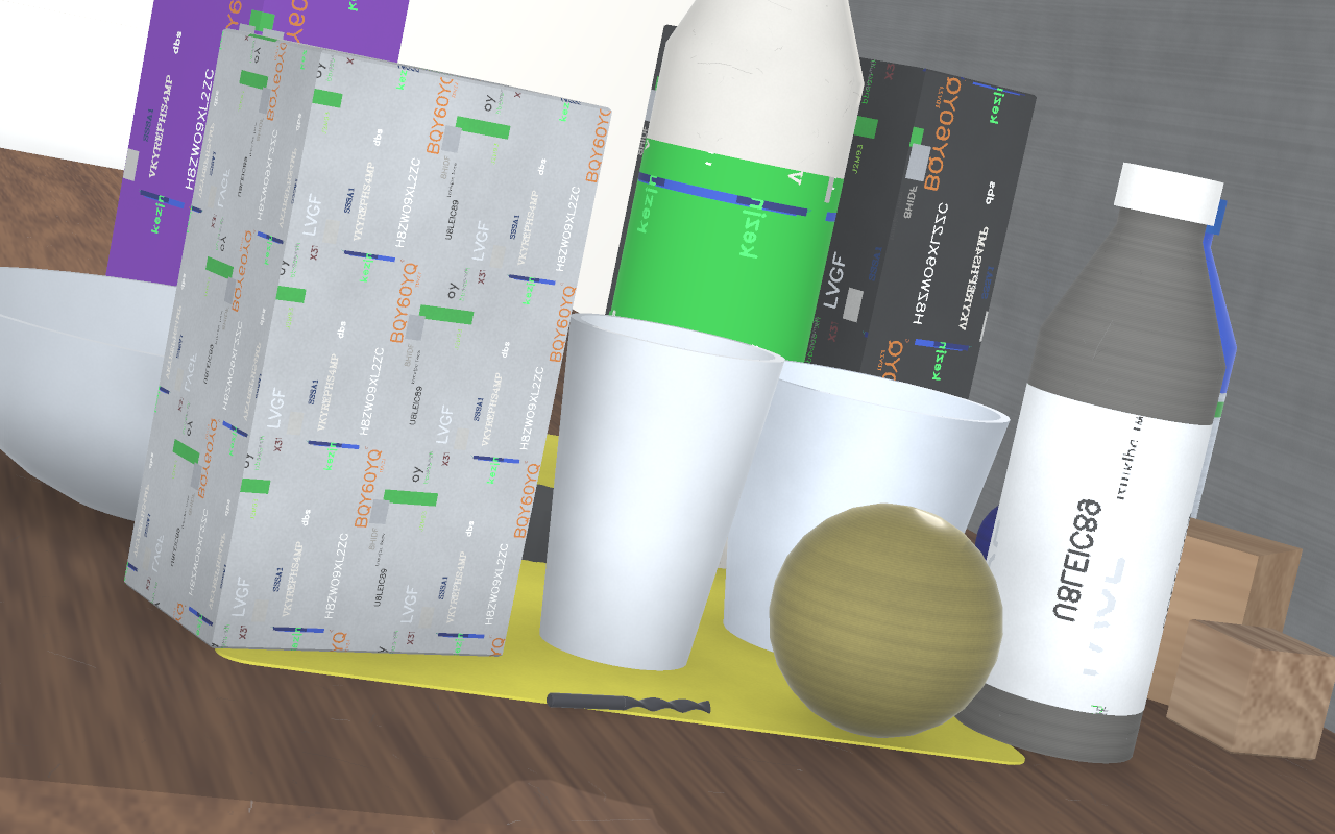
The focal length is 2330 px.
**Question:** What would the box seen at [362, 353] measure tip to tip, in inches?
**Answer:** 6.3

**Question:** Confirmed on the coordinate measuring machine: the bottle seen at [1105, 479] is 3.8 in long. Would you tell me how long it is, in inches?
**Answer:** 3.8

